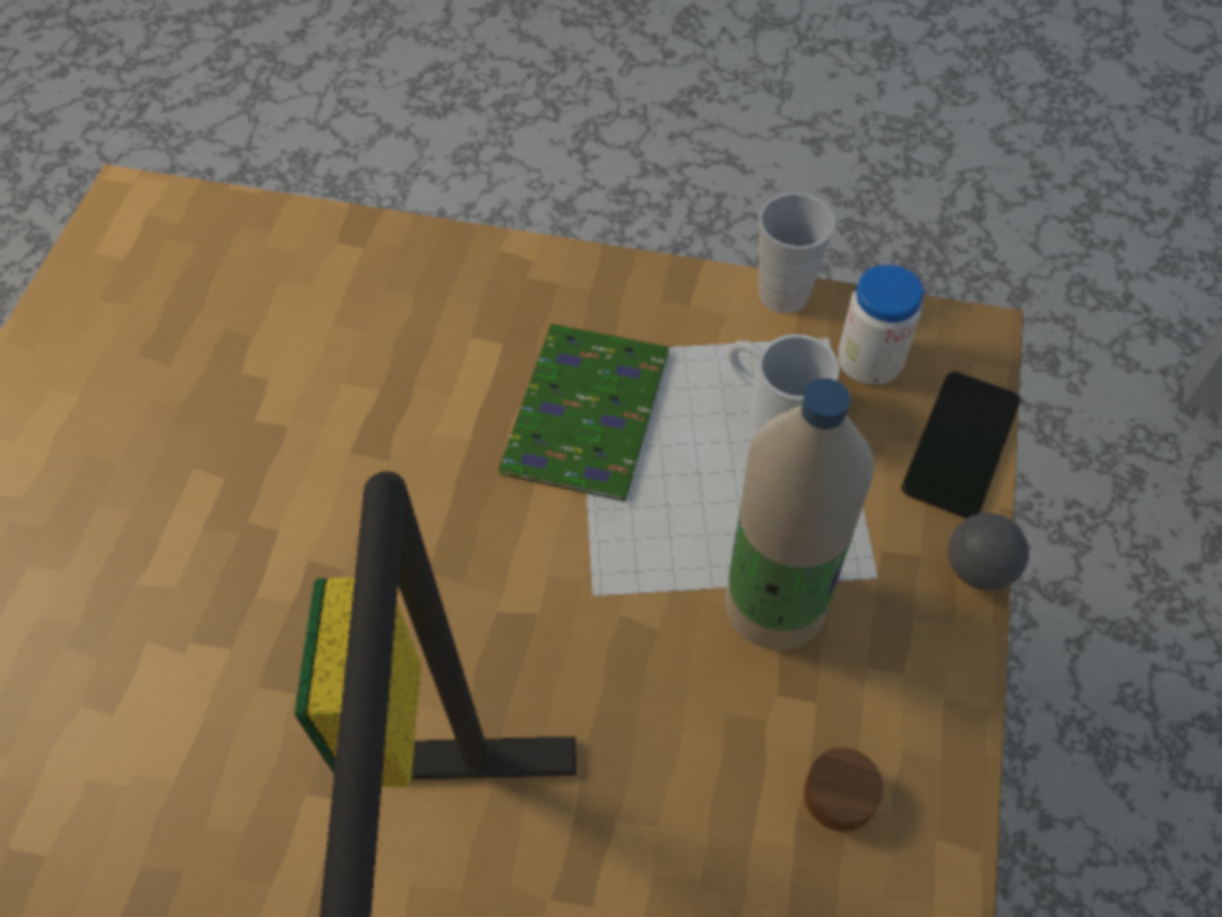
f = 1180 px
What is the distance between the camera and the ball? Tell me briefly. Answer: Approximately 38.6 in.
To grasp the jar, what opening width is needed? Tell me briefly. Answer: About 2.5 in across.
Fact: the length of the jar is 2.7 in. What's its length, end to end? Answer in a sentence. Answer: It's 2.7 in long.
